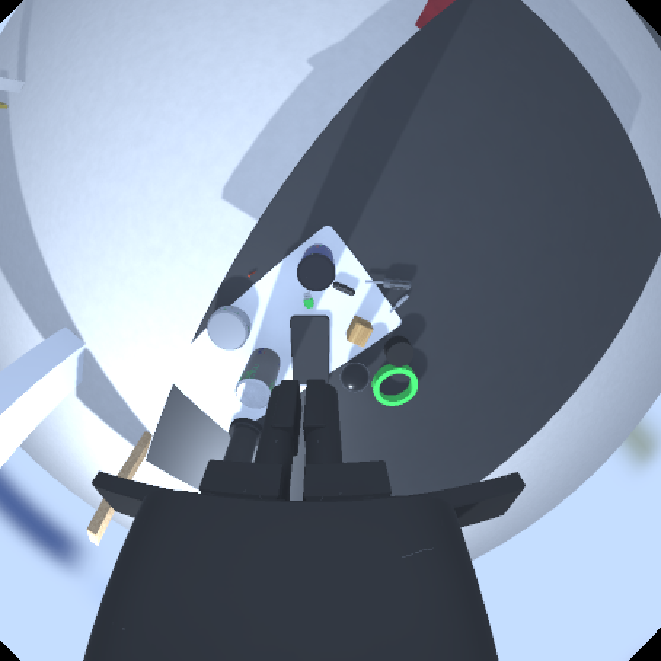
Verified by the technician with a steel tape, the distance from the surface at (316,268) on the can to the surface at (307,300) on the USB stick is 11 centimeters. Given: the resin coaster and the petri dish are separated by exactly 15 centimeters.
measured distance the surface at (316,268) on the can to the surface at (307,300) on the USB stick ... 11 centimeters
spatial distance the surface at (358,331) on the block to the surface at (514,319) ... 27 centimeters
